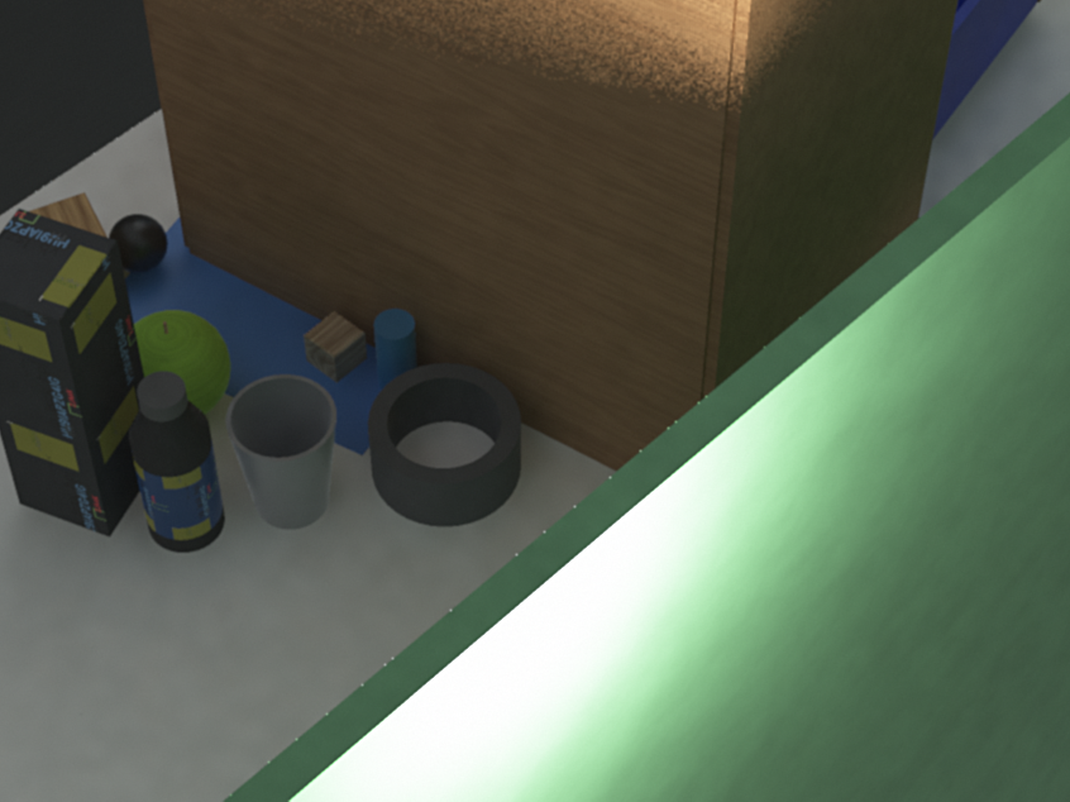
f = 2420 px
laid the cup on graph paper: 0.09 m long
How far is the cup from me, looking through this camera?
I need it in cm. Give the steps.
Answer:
Real size ~ 9.0 cm (as stated)
Edges: (281, 375), (281, 528)
Size in the image = 528 - 375 = 153 px
Distance = focal length * real size / size in the image = 2420 * 9.0 / 153 = 142.4 cm
